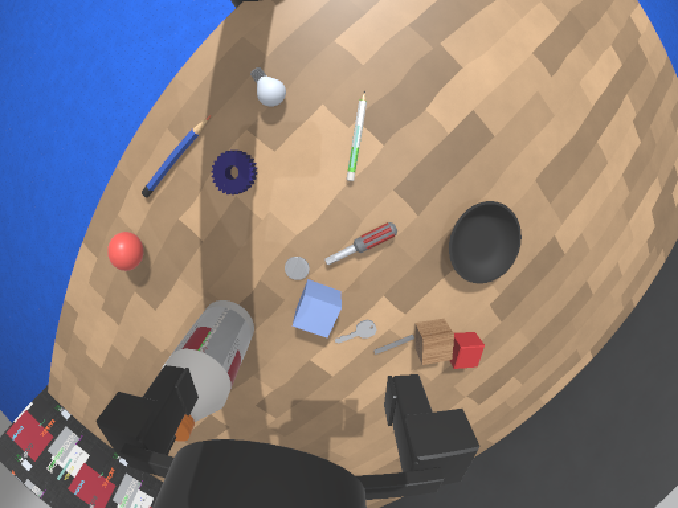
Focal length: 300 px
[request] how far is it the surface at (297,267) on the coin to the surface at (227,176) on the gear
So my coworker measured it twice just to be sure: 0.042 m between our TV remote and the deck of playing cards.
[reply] 0.113 m
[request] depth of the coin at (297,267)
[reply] 0.296 m
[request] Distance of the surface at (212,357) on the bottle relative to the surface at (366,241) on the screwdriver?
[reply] 0.172 m
